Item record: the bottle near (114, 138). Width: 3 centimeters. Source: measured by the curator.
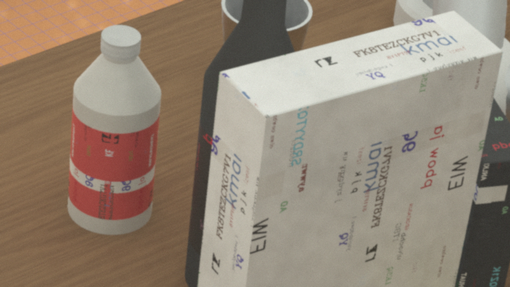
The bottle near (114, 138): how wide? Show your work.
Actual span = 3.0 cm (your figure)
Answer: 3.0 cm
